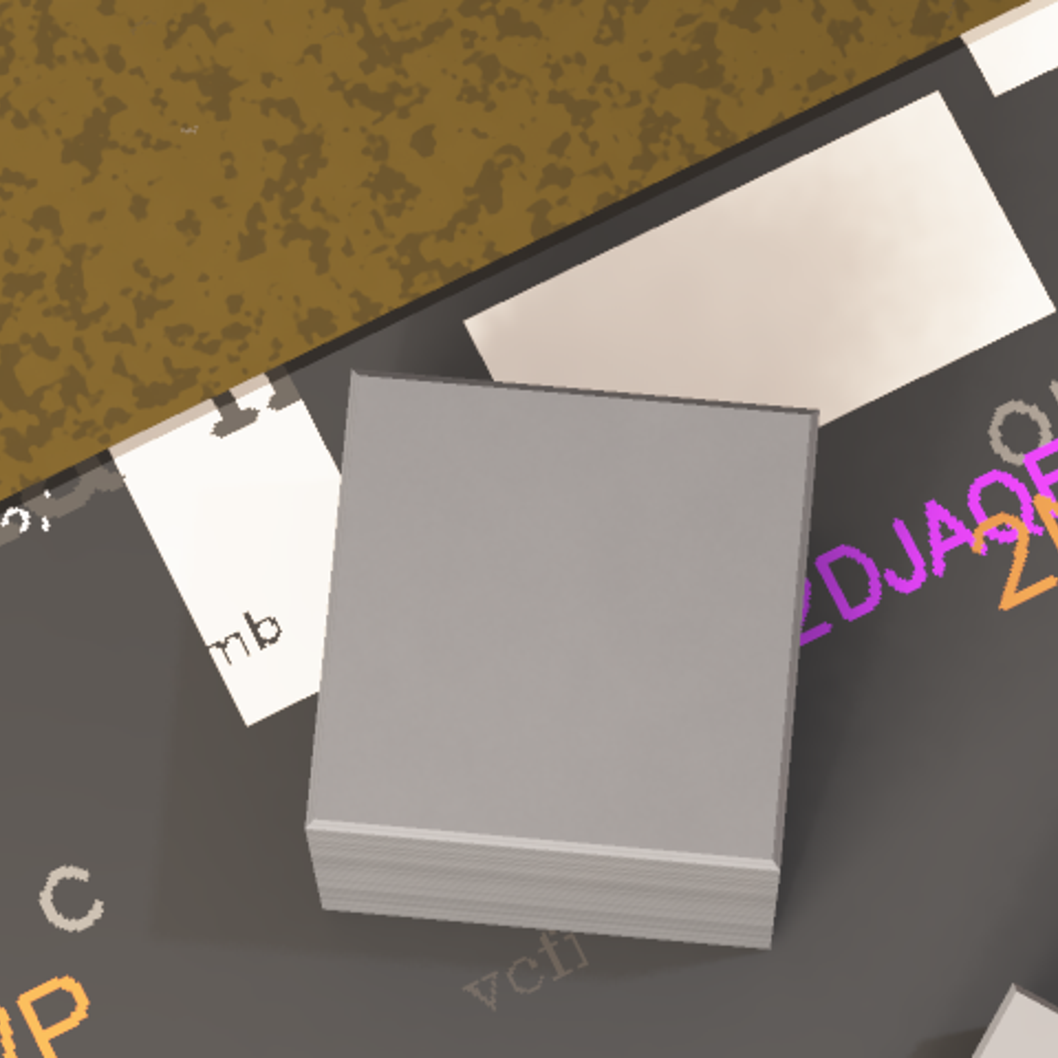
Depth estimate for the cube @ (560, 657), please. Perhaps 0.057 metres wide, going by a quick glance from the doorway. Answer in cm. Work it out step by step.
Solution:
True span ≈ 4.9 cm
Opposite edges: (324, 637), (794, 679)
Apparent span = √((794 − 324)² + (679 − 637)²) = 472 px
Focal length ≈ 7150 px
Depth = focal length × true span ÷ apparent span = 7150 × 4.9 ÷ 472 = 74.2 cm
